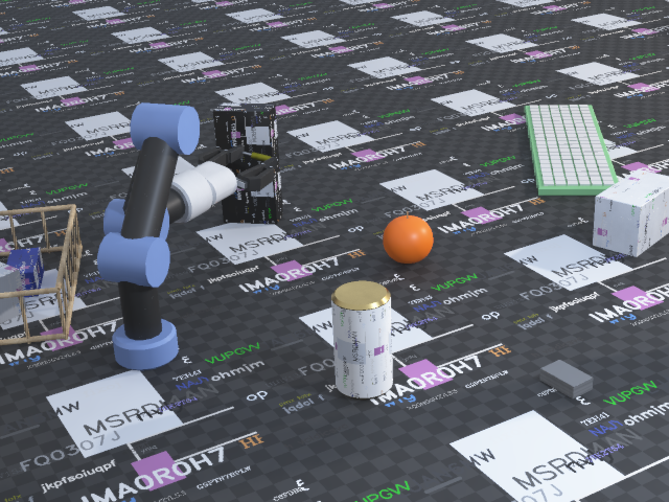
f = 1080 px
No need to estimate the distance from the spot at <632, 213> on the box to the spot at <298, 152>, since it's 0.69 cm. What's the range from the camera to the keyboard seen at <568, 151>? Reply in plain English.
I'd say 1.88 m.
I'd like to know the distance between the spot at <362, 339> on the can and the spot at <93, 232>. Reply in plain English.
That's roughly 0.66 m.
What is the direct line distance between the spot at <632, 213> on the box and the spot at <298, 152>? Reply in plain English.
About 0.69 m, going by the photo. Is 0.69 cm a typo?
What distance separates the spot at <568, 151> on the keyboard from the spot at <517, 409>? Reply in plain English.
Around 0.79 m.
